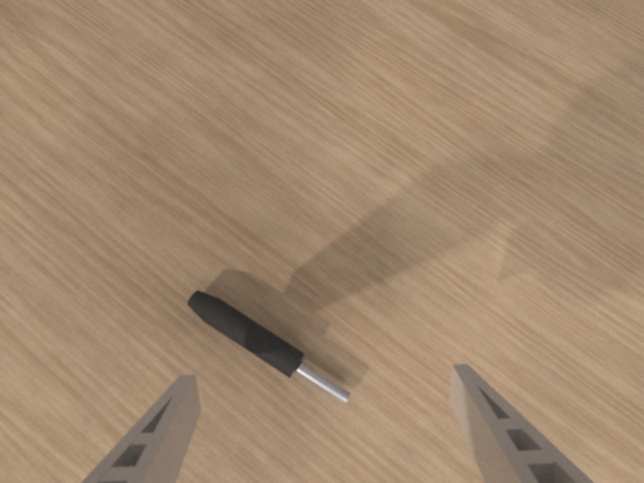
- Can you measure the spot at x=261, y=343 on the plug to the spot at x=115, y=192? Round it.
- 7 cm
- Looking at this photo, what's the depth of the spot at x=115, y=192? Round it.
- 13 cm
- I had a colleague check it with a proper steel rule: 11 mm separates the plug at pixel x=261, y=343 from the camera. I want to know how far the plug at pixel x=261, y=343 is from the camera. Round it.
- It looks closer to 11 cm, so I'd double-check that 11 mm.
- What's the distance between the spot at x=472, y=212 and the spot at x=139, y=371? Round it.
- 13 cm
